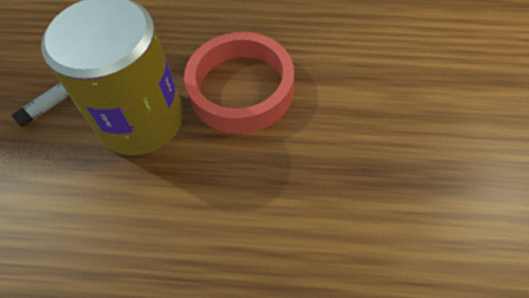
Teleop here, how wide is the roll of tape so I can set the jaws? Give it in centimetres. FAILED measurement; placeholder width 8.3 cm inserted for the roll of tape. 9.3cm
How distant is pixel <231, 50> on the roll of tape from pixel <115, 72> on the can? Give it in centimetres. 15cm
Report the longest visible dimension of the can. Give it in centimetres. 12.3cm
